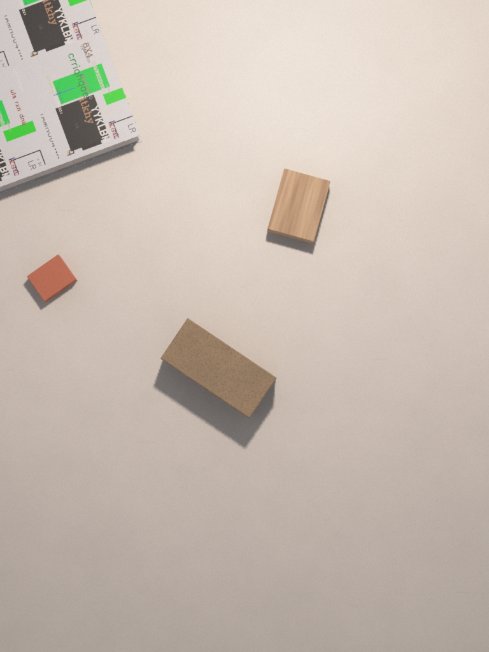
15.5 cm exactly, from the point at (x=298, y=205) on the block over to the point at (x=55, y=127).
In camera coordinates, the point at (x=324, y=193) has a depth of 82 cm.
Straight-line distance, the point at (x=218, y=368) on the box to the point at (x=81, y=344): 9.1 cm.
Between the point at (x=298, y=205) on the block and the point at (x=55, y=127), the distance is 15.5 cm.
